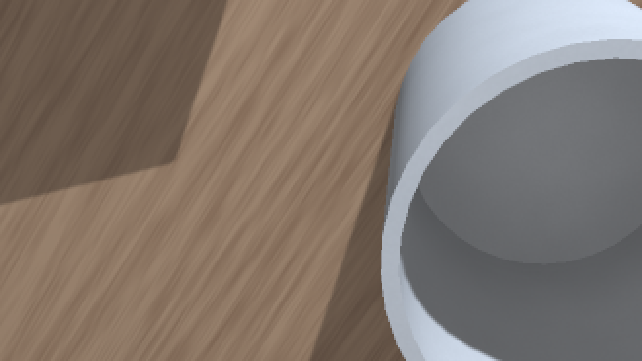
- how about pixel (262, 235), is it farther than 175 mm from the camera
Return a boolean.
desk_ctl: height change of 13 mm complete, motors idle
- True
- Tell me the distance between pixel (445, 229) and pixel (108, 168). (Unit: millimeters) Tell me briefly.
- Around 87 mm.
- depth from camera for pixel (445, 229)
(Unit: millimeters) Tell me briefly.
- 254 mm.
